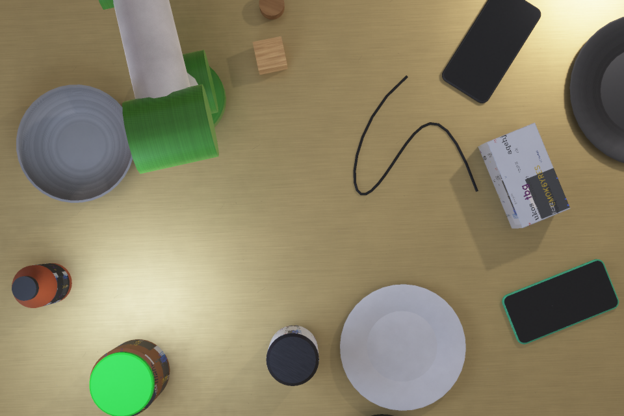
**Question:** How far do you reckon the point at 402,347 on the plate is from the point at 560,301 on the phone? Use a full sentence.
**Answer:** From the point at 402,347 on the plate to the point at 560,301 on the phone it is 223 mm.

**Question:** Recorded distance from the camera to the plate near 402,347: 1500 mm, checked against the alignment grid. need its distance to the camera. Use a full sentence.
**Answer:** The camera sees the plate near 402,347 at a depth of 1500 mm.

